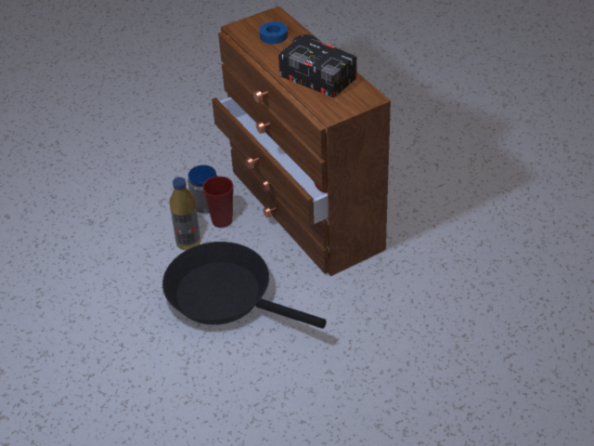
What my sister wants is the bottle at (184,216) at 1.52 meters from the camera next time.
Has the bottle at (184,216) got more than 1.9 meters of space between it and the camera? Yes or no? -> Yes.
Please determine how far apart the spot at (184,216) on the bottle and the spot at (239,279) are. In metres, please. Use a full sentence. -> The 3D distance between the spot at (184,216) on the bottle and the spot at (239,279) comes to 0.19 meters.
